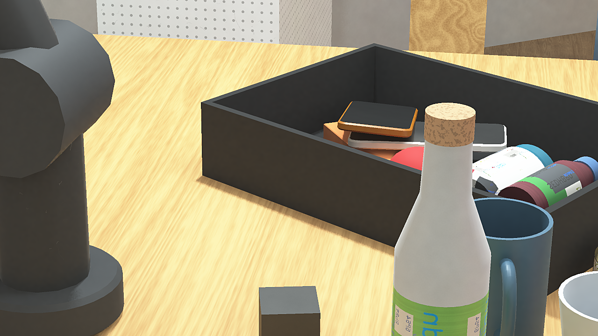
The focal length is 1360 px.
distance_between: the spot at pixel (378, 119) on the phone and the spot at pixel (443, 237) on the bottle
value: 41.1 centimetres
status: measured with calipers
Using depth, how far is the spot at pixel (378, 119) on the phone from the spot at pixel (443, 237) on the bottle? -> I'll go with the given 41.1 centimetres.
